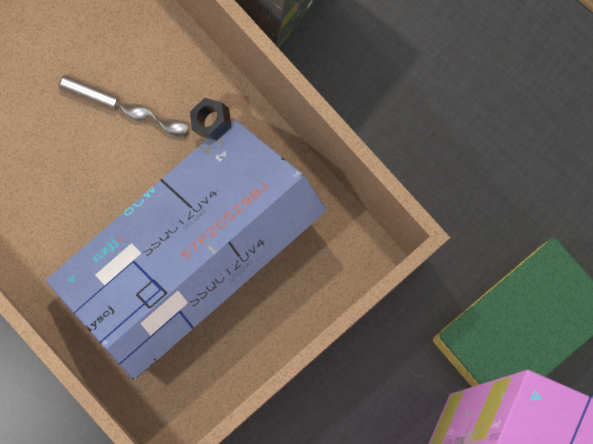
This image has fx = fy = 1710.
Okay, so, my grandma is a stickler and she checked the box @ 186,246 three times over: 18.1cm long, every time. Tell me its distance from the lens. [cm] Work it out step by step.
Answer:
True span ≈ 18.1 cm, as given
Edges: (89, 330), (284, 159)
Span in the image = sqrt((284 - 89)^2 + (330 - 159)^2) = 259 px
Depth = focal length * true span / span in the image = 1710 * 18.1 / 259 = 119.5 cm
